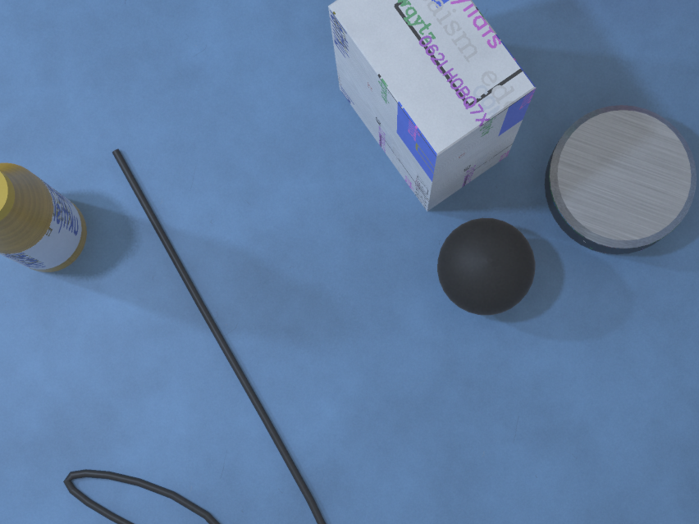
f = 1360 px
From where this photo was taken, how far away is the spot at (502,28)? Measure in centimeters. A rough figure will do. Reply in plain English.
Maybe 84 cm.
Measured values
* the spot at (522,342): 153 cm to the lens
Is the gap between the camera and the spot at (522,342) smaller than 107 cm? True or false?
false
